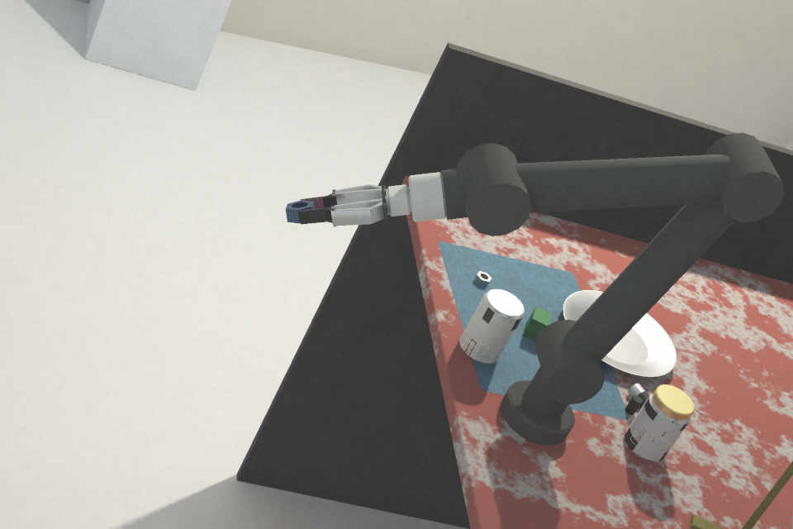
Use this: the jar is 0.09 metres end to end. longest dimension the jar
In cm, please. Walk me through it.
Real span ~ 9.0 cm (your figure)
There's nothing to calculate: the length is 9.0 cm.
